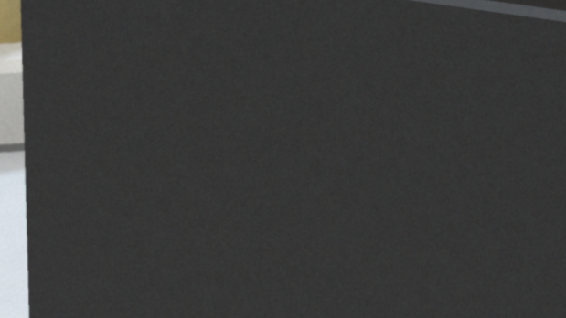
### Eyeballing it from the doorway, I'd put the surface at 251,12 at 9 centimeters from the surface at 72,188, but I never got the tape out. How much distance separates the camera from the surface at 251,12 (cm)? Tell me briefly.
Measured from the camera, the surface at 251,12 is 68.5 centimeters away.

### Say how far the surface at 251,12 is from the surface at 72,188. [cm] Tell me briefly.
A string stretched from the surface at 251,12 to the surface at 72,188 would measure 6.9 centimeters.

